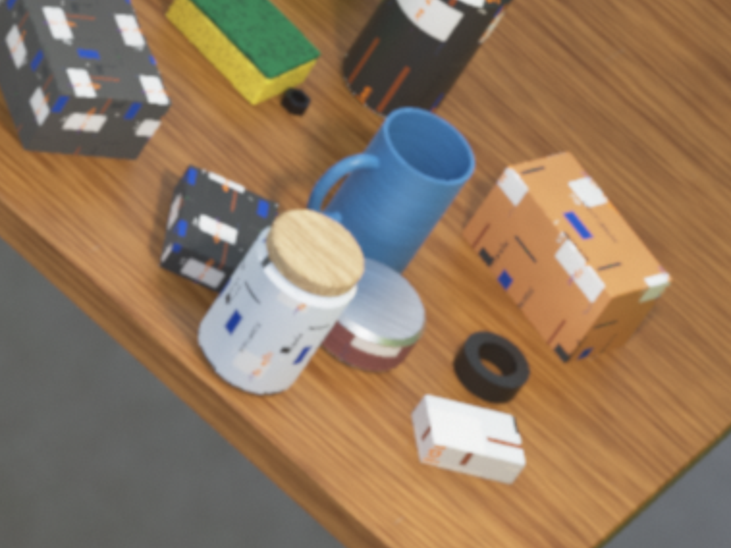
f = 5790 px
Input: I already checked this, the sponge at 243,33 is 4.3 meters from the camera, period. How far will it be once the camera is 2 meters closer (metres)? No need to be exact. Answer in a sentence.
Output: That would be 2.3 meters.
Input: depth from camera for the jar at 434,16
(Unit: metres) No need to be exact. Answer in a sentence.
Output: The distance between the lens and the jar at 434,16 is 4.3 meters.
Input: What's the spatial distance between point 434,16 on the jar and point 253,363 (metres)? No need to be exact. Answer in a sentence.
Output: Taking depth into account, point 434,16 on the jar and point 253,363 are 0.4 meters apart.
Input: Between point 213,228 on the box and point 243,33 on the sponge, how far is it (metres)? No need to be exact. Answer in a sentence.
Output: The direct distance between point 243,33 on the sponge and point 213,228 on the box works out to 0.2 meters.
